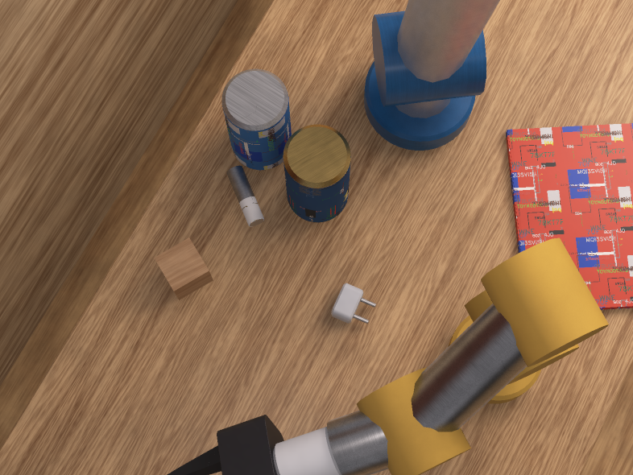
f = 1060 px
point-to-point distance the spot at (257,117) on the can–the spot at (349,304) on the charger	214 mm
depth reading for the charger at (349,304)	1086 mm
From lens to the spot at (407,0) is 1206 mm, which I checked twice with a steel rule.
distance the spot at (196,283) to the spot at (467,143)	332 mm
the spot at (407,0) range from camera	1206 mm
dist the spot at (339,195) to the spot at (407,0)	278 mm
